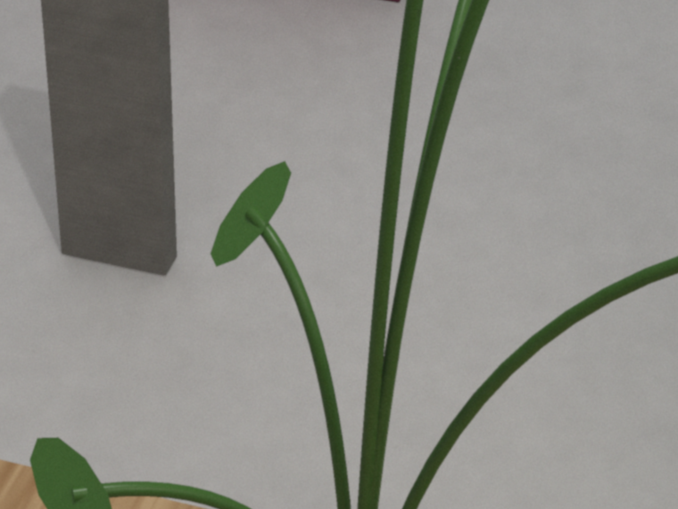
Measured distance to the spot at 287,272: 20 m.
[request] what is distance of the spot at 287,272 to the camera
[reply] That 20 m doesn't fit this picture. I'd estimate 20 inches.
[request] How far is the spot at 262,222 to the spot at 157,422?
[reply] roughly 56.9 inches
